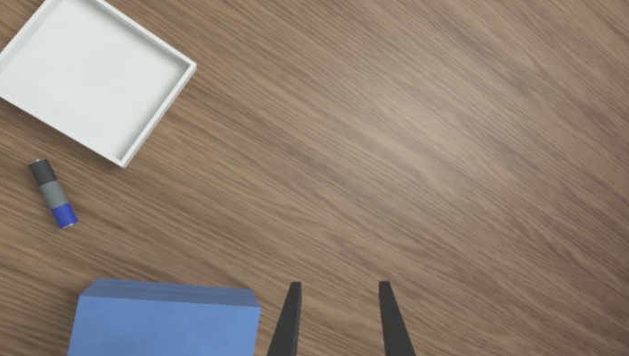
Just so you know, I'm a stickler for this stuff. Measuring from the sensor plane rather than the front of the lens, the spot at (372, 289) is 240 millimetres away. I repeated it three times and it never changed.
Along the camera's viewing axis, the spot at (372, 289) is 240 millimetres out.
